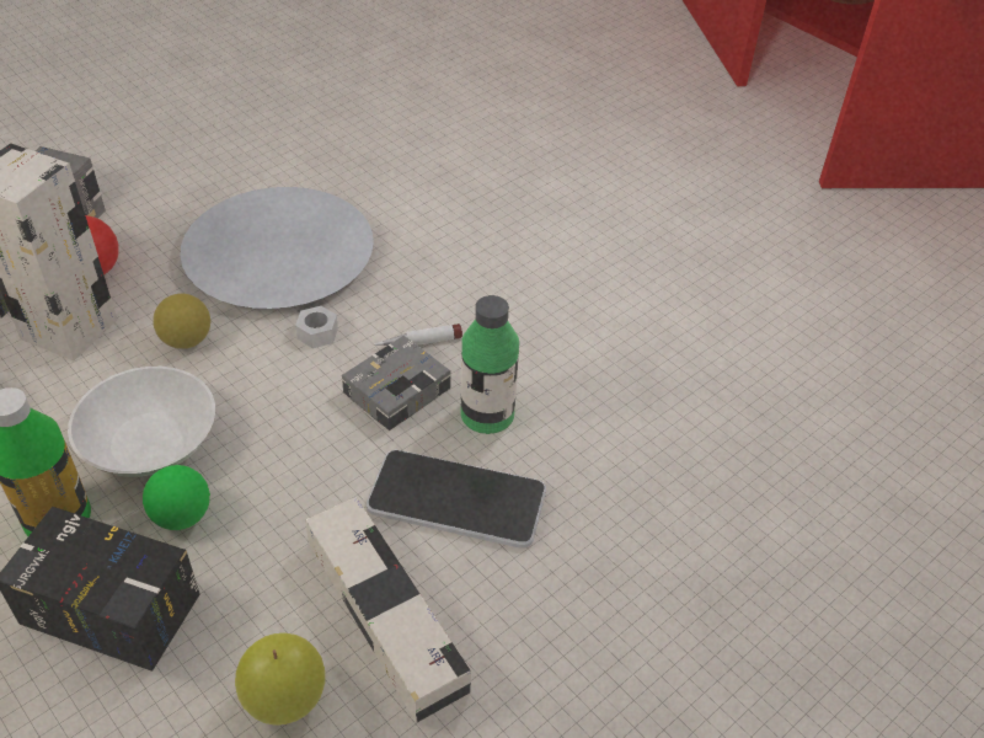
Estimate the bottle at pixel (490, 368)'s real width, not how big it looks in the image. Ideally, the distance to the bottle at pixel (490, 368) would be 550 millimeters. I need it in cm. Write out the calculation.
Depth: about 96.4 cm
Edge pixels: (461, 364), (516, 365)
Size in pixels = sqrt((516 - 461)^2 + (365 - 364)^2) = 55 px
Focal length: about 1050 px
True size = depth * size in pixels / focal length = 96.4 * 55 / 1050 = 5.0 cm
